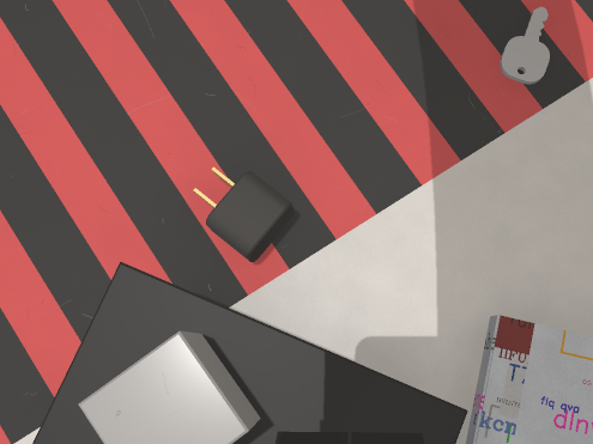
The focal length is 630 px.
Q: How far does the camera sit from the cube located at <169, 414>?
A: 6.3 in
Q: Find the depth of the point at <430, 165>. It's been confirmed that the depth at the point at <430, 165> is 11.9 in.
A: 11.9 in
